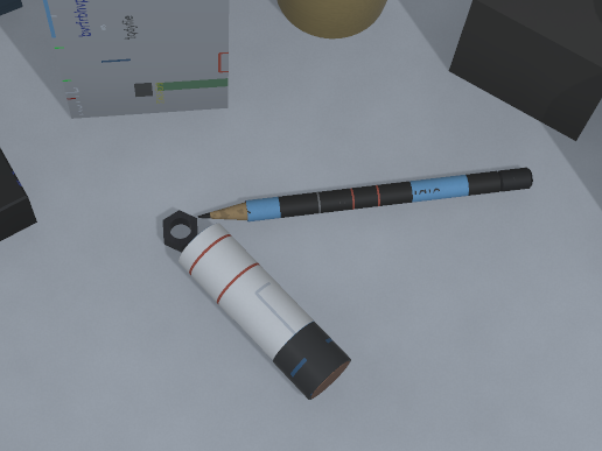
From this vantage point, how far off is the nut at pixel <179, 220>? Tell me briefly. Roughly 20.1 in from the viewpoint.
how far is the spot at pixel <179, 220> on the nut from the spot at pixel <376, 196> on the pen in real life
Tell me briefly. Straight line: 2.9 in.
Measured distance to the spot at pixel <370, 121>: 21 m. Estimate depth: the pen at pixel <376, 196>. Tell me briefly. 20.2 in, roughly.
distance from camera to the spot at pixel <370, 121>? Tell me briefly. It looks closer to 21 in, so I'd double-check that 21 m.
